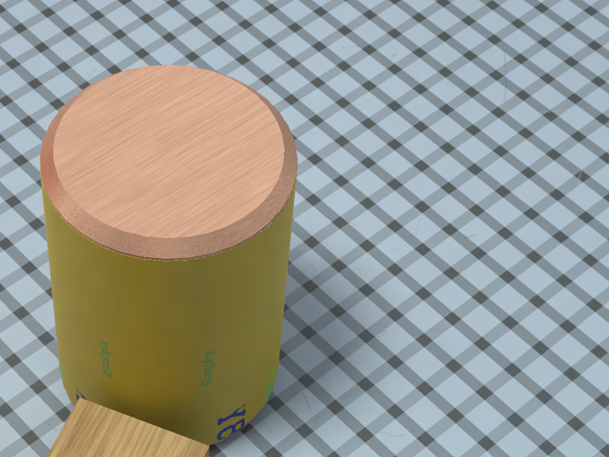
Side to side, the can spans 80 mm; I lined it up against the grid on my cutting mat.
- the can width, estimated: 80 mm
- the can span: 126 mm
